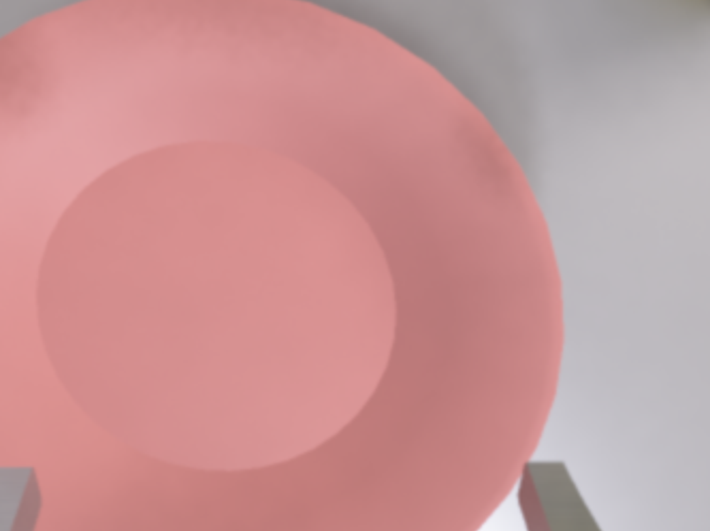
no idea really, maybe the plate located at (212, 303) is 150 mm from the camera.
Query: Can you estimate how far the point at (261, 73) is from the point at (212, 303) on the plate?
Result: 57 mm
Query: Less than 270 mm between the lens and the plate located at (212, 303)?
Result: yes
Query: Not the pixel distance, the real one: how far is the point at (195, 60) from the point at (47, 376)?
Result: 86 mm
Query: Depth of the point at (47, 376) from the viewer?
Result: 182 mm
